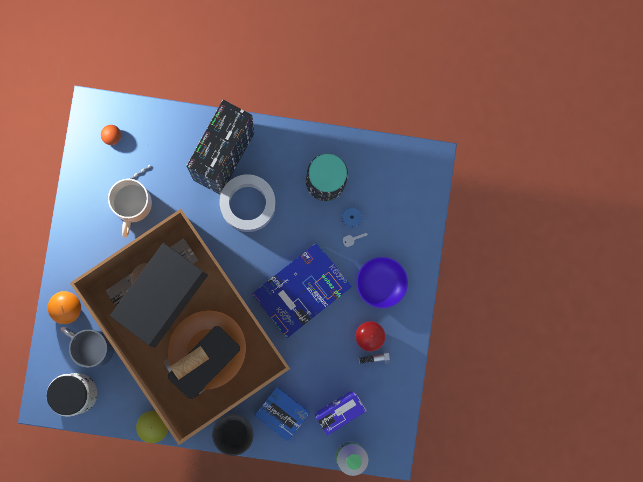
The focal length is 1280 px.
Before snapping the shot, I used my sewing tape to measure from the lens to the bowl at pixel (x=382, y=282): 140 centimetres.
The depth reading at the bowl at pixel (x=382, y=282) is 140 centimetres.
